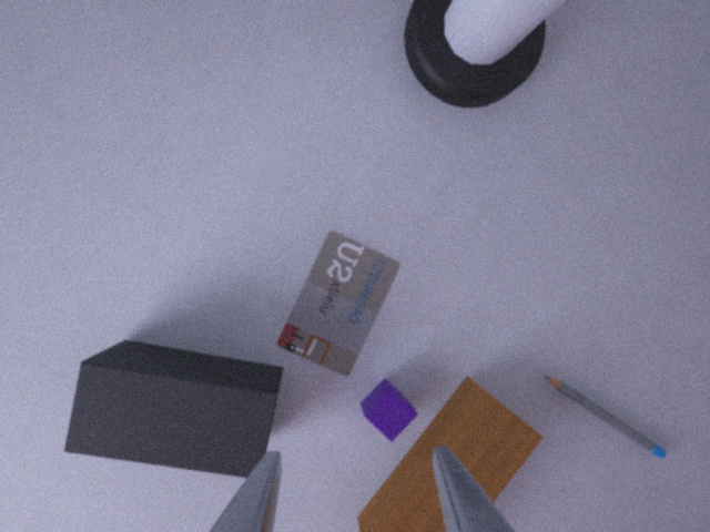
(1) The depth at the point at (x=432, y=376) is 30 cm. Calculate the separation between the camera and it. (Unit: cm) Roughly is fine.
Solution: 30 cm
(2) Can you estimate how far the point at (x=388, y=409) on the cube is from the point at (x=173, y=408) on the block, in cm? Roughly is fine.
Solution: 13 cm
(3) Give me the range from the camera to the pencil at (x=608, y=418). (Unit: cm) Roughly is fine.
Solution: 31 cm
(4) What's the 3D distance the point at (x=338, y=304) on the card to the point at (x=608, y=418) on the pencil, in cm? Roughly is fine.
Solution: 21 cm
